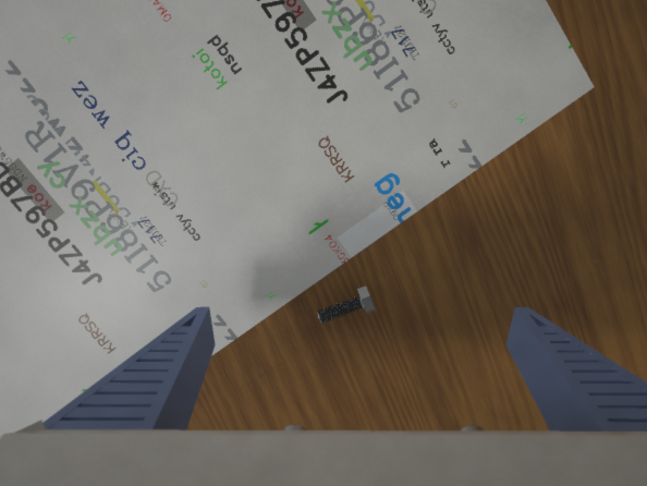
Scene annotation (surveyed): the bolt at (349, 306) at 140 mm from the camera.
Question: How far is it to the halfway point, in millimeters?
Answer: It works out to 70 mm.

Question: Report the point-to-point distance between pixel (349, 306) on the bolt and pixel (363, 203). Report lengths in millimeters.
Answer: 34 mm

